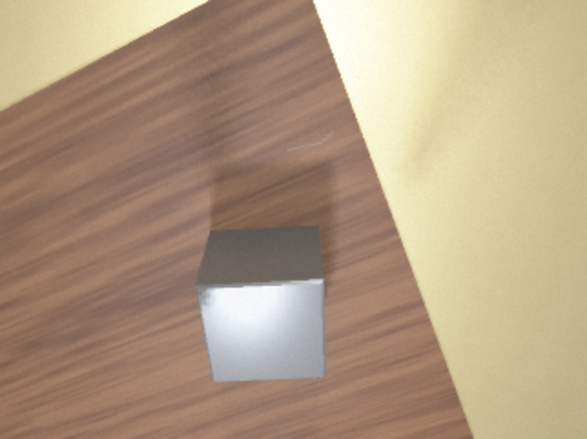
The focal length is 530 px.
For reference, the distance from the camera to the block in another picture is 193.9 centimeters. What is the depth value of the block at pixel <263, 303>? Around 16.4 centimeters.
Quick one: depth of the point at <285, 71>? Around 17.6 centimeters.
